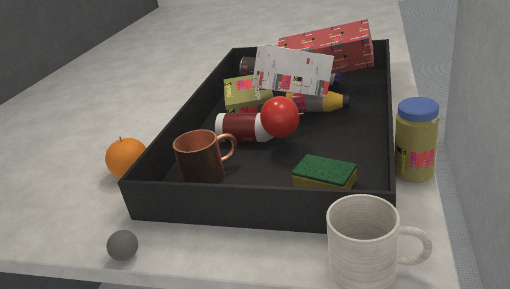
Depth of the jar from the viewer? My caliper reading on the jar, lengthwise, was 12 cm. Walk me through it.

Actual span ≈ 12.0 cm, as given
Endpoints: (415, 182), (418, 97)
Span in pixels = √((418 - 415)² + (182 - 97)²) = 85 px
Focal length ≈ 420 px
Depth = focal length × actual span / span in pixels = 420 × 12.0 / 85 = 59.3 cm
